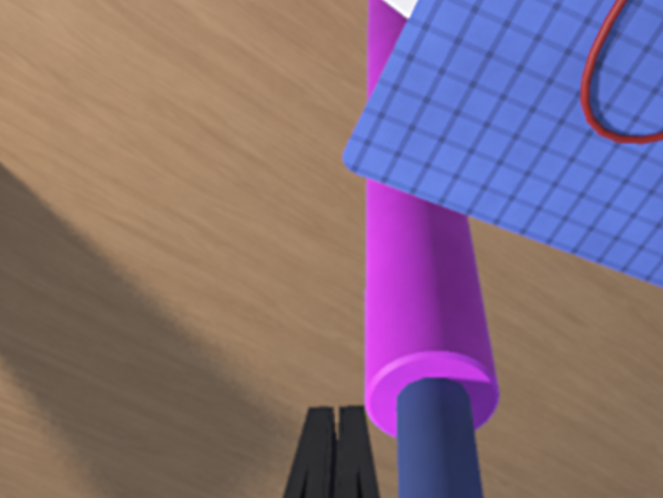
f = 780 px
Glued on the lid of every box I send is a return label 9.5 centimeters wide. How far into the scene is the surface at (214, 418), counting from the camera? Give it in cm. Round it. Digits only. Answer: 199
